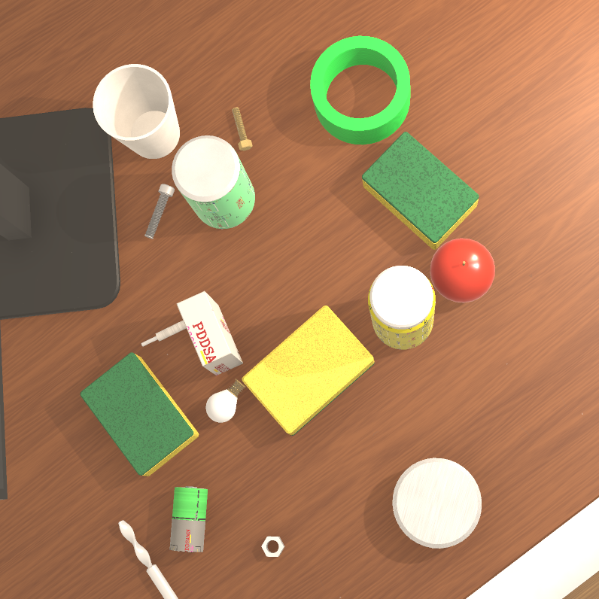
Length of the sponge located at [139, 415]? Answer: About 10.8 centimetres.
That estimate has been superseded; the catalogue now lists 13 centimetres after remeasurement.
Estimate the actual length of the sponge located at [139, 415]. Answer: 13 centimetres.
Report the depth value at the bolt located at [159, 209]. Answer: About 151.1 centimetres.
